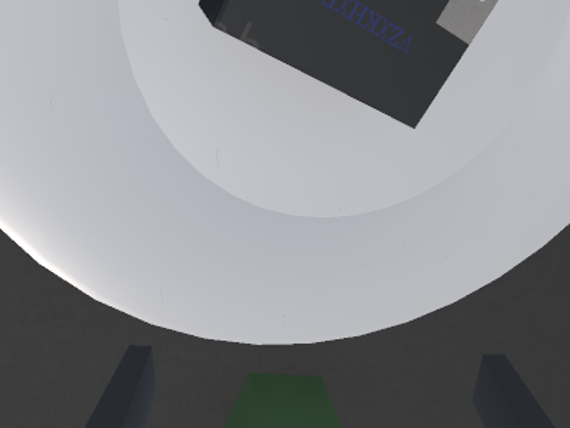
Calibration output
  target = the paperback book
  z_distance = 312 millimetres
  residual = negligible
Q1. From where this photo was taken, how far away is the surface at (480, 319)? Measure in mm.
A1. 259 millimetres

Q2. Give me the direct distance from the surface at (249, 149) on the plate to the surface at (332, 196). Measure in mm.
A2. 38 millimetres

